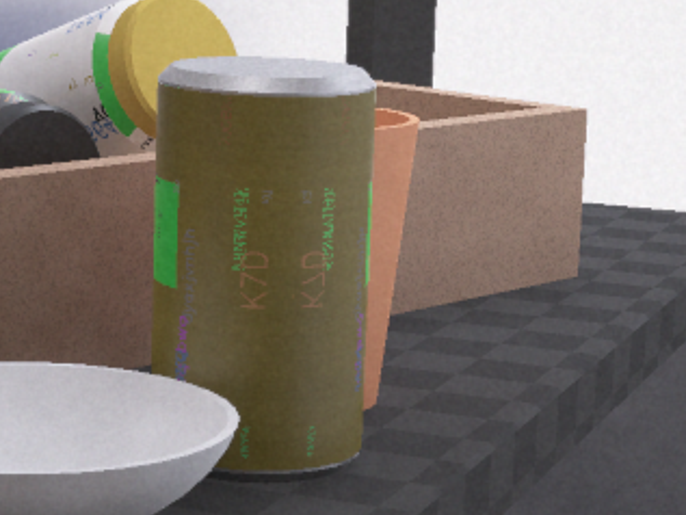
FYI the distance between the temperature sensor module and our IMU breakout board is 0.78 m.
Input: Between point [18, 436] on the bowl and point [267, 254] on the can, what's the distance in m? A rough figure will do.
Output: ~0.09 m.
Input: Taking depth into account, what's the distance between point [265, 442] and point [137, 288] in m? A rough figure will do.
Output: ~0.15 m.
